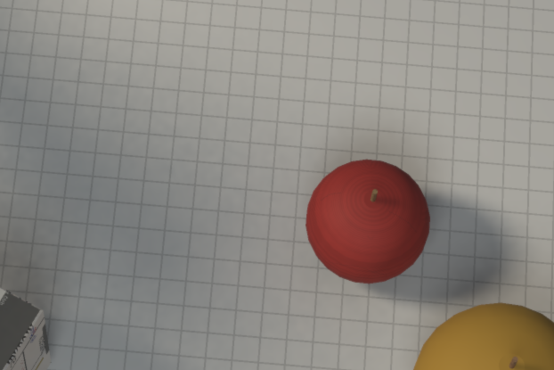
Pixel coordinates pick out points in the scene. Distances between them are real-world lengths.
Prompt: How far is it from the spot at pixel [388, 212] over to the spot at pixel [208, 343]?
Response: 0.114 meters

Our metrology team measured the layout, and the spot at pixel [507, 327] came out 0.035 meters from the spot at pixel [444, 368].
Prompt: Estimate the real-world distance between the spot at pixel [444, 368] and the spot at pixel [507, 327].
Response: 0.035 meters

